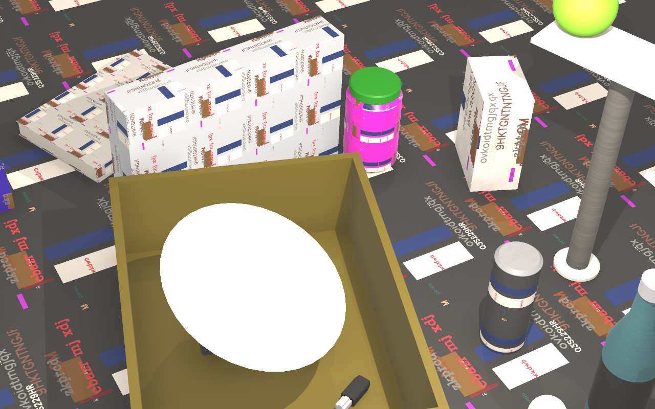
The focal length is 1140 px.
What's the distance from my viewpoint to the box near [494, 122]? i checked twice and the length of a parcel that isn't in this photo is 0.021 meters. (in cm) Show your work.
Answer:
Actual span: about 17.9 cm
Edge pixels: (485, 191), (504, 55)
Span in the image = sqrt((504 - 485)^2 + (191 - 55)^2) = 137 px
Distance = focal length * actual span / span in the image = 1140 * 17.9 / 137 = 148.9 cm
